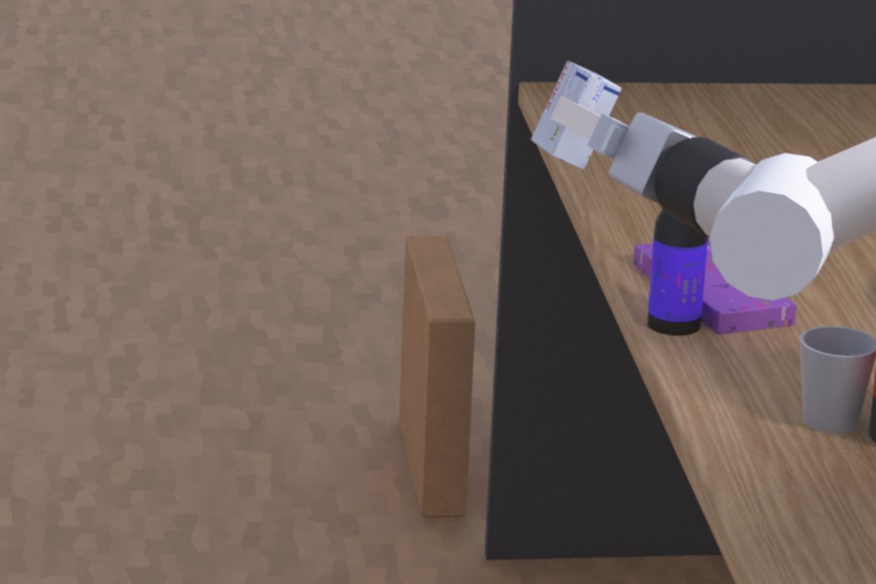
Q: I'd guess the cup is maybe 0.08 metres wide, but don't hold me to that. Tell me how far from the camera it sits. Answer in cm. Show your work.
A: True span ≈ 6.0 cm
Endpoints: (802, 379), (869, 379)
Span in pixels = 869 − 802 = 67 px
Focal length ≈ 2640 px
Depth = focal length × true span / span in pixels = 2640 × 6.0 / 67 = 236.4 cm
